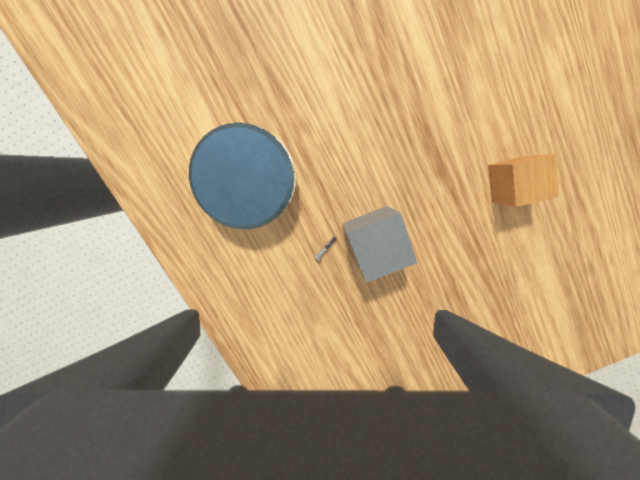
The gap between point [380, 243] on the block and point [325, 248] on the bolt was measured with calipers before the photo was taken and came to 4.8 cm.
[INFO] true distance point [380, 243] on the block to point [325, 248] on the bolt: 4.8 cm
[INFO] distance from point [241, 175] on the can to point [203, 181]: 2.5 cm
